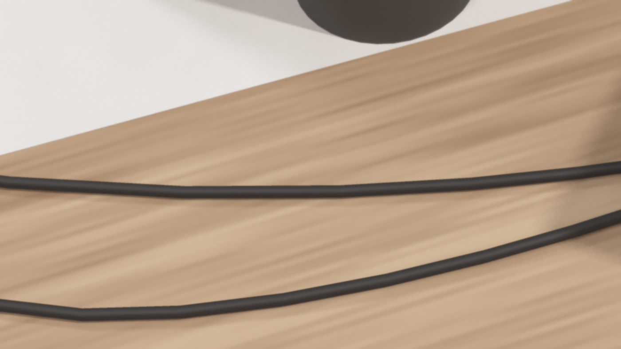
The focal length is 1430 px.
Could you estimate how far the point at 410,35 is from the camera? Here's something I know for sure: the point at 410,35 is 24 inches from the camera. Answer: 24 inches.
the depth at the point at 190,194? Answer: It's 22.5 inches away.
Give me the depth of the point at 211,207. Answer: Depth: 22.5 inches.
